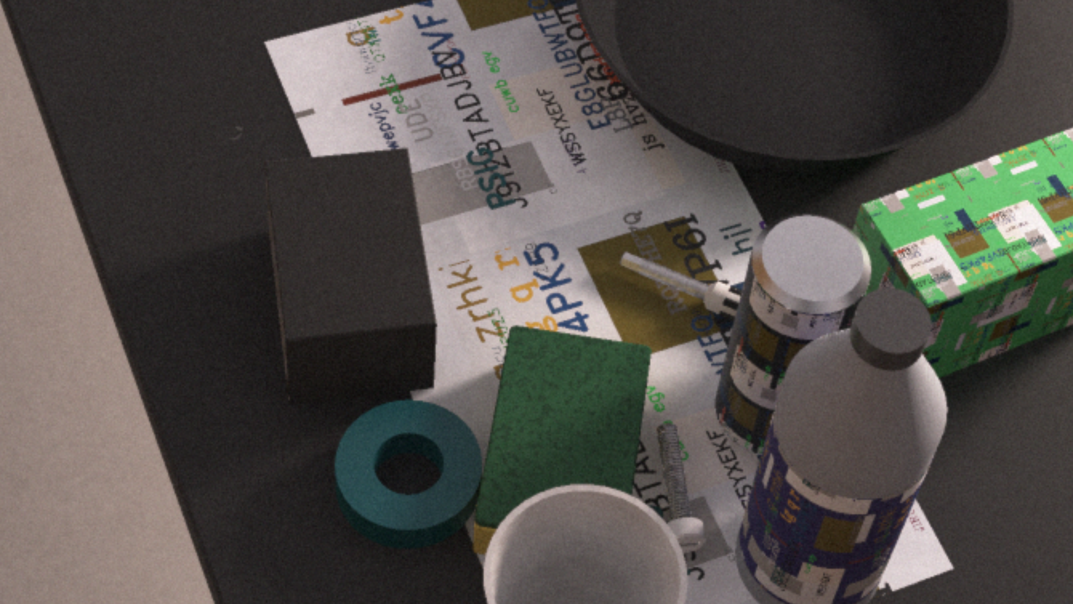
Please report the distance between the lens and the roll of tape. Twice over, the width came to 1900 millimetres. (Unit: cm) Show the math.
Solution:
1900 millimetres can't be right, so I'll go by the picture.
Actual size ≈ 6.6 cm
Endpoints: (335, 475), (481, 475)
Apparent size = 481 - 335 = 146 px
Focal length ≈ 2160 px
Depth = focal length · actual size / apparent size = 2160 · 6.6 / 146 = 97.6 cm
